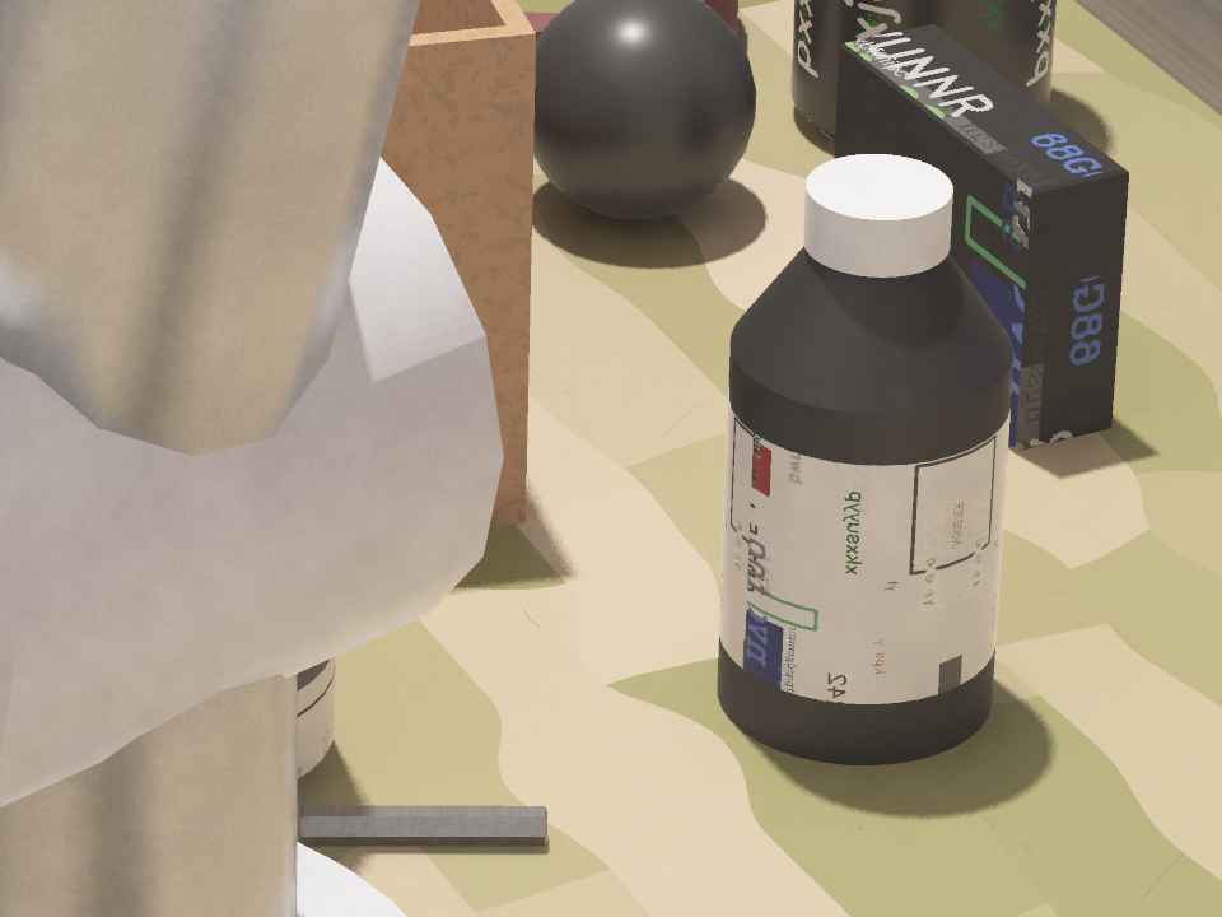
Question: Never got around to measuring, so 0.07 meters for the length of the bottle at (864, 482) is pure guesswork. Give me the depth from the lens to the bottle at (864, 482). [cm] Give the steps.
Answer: Physical size ≈ 12.8 cm
Edge pixels: (852, 765), (880, 154)
Apparent size = √((880 - 852)² + (765 - 154)²) = 612 px
Focal length ≈ 6750 px
Distance from the camera = focal length × physical size / apparent size = 6750 × 12.8 / 612 = 141.2 cm
